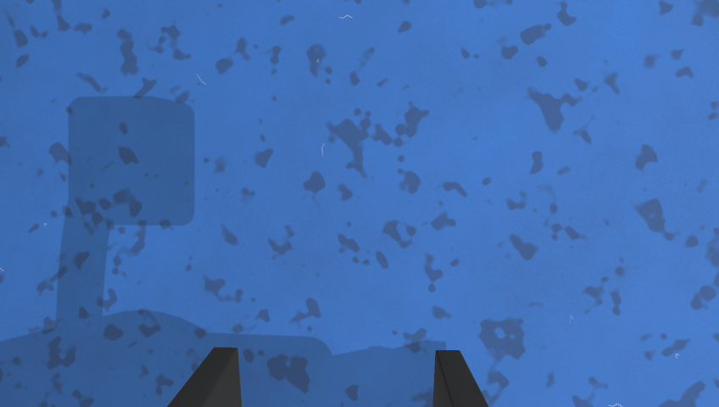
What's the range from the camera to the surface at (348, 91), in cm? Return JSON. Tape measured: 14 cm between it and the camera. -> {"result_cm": 14}
